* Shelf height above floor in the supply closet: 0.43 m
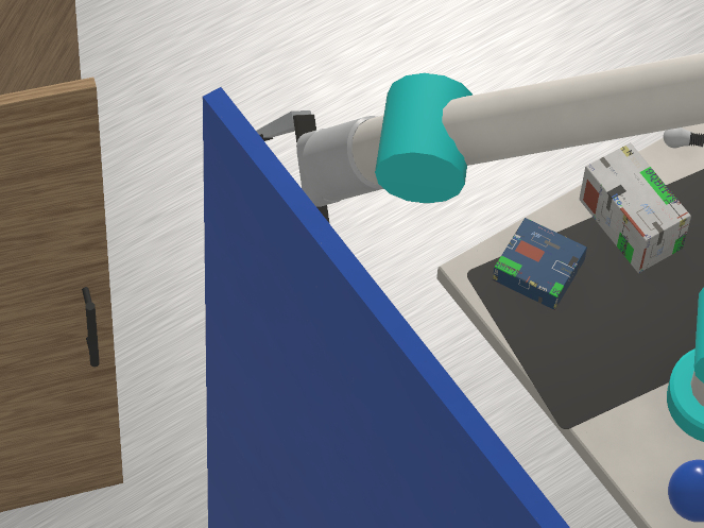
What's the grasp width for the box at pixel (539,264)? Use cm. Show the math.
Depth ≈ 300.3 cm
Edges: (506, 246), (573, 280)
Size in pixels = √((573 − 506)² + (280 − 246)²) = 75 px
Focal length ≈ 2660 px
Physical size = depth × size in pixels ÷ focal length = 300.3 × 75 ÷ 2660 = 8.5 cm
